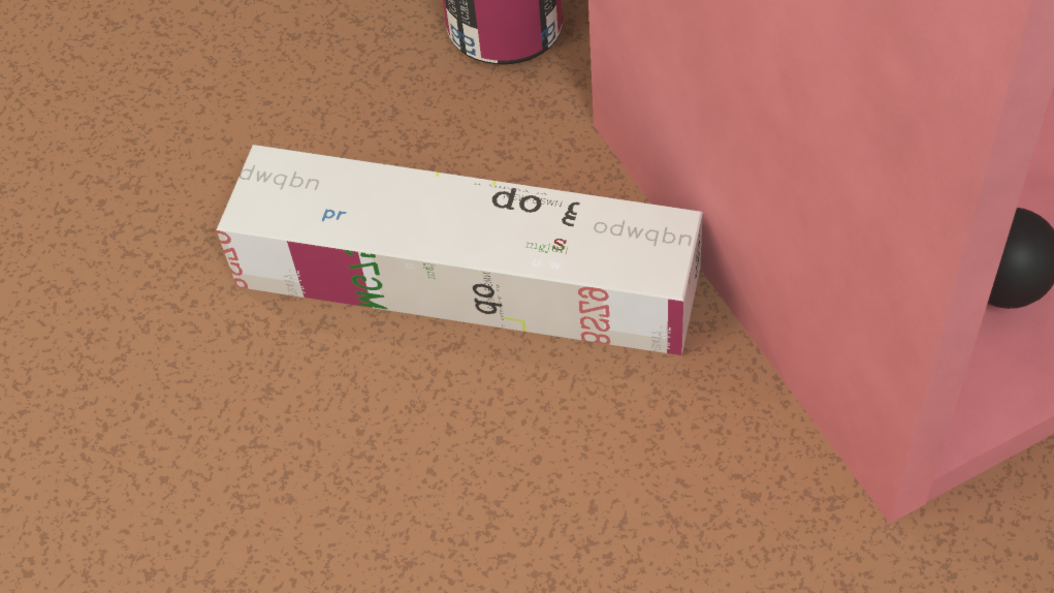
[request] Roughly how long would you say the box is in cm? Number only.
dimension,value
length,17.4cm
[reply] 17.4
